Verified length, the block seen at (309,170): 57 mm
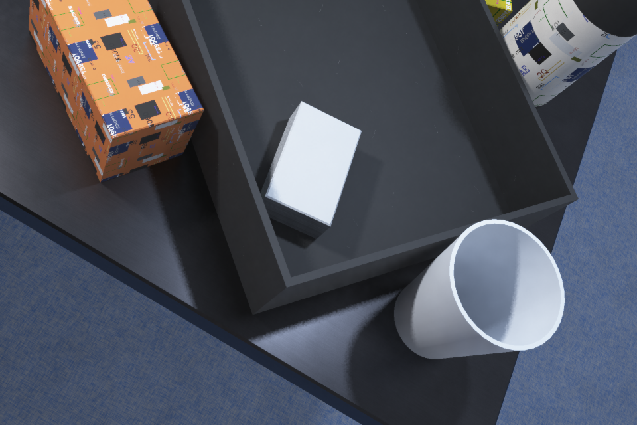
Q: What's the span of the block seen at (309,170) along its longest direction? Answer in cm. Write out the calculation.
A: Real size ≈ 5.7 cm (as stated)
So the length is 5.7 cm.
